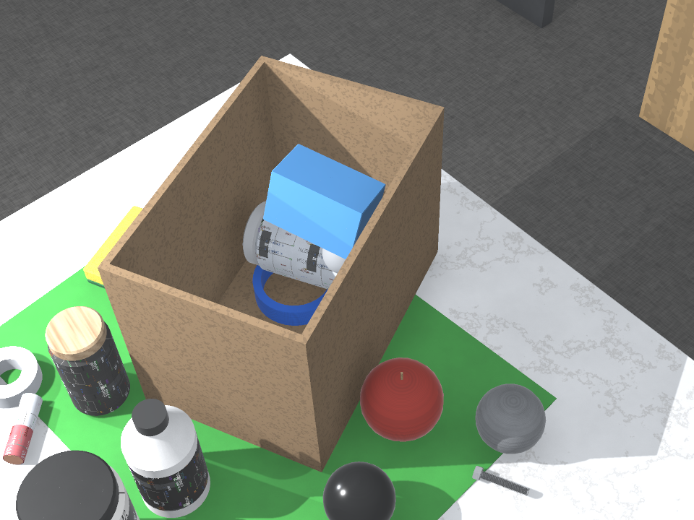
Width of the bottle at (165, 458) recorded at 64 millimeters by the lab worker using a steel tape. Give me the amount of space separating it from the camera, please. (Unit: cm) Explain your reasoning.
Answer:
True size ≈ 6.4 cm, as given
Opposite edges: (131, 471), (199, 443)
Size in the image = √((199 − 131)² + (471 − 443)²) = 74 px
Focal length ≈ 1030 px
Depth = focal length × true size ÷ size in the image = 1030 × 6.4 ÷ 74 = 89.1 cm
